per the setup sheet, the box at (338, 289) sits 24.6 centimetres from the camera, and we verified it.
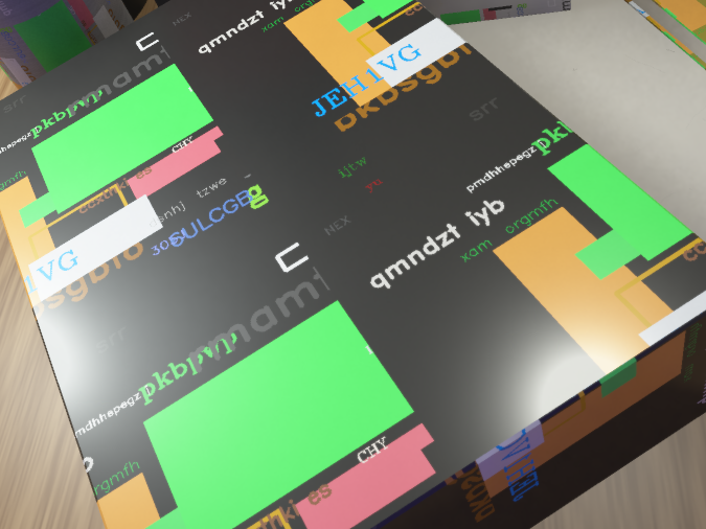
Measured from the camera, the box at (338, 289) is 24.6 centimetres away.
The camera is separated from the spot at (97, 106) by 32.4 centimetres.
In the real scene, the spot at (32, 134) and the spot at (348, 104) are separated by 13.3 centimetres, point to point.
